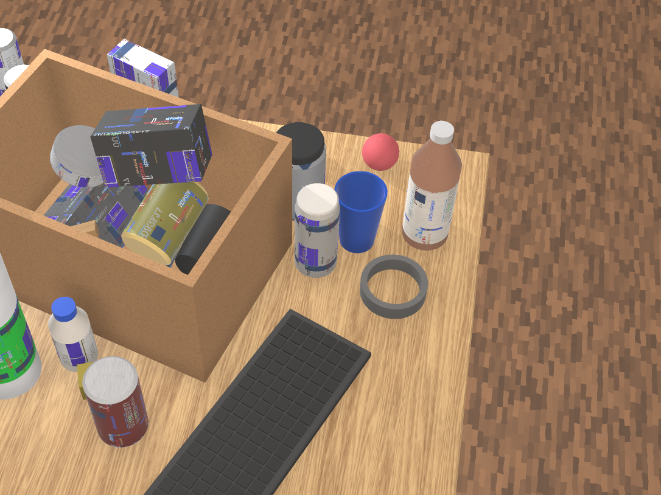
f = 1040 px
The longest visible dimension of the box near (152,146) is 15 centimetres.
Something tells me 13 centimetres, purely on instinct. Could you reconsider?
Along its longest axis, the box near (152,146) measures 15 centimetres.
